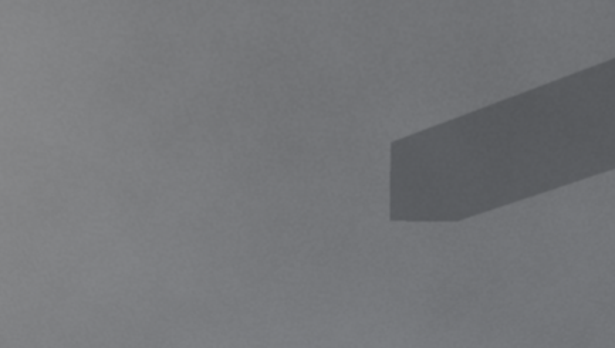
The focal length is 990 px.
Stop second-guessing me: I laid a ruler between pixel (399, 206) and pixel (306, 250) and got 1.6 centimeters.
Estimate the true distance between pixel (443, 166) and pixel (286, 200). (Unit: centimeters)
2.4

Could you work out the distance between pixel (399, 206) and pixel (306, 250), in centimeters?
1.6

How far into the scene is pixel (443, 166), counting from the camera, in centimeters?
14.7

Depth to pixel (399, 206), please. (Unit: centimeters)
14.9

